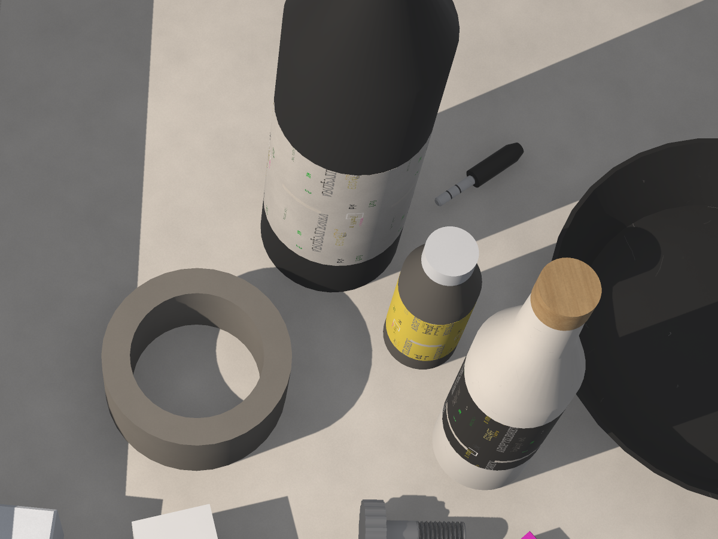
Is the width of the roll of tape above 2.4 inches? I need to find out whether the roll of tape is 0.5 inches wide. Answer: yes
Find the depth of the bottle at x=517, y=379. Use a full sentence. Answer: Along the camera's viewing axis, the bottle at x=517, y=379 is 30.3 inches out.
